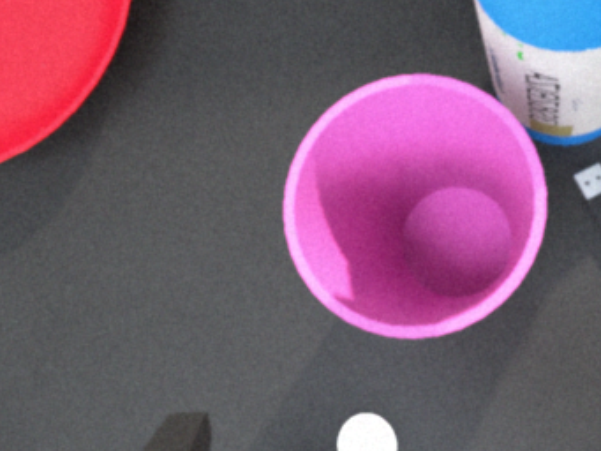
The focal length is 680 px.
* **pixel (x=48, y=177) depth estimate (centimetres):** 37.6
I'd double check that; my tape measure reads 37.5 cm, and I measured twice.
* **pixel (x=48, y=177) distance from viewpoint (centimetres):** 37.5
